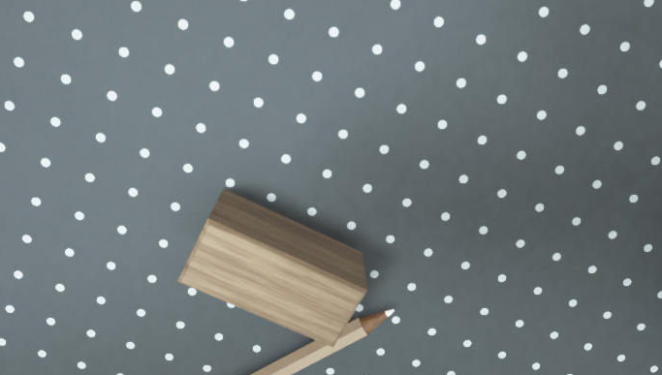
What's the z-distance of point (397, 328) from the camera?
262 mm.
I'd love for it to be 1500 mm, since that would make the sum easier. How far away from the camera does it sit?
262 mm.
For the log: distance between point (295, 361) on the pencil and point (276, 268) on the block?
67 mm.
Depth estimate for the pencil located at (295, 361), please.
257 mm.
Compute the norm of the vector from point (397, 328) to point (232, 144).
116 mm.
